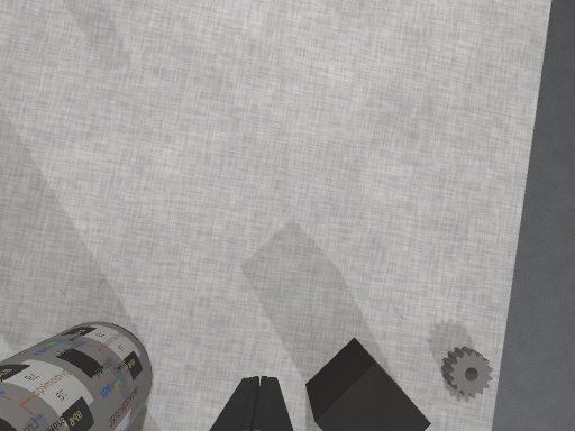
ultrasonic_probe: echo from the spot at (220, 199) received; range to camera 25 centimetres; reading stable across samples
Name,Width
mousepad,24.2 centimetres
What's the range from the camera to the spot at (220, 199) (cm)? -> 25 centimetres
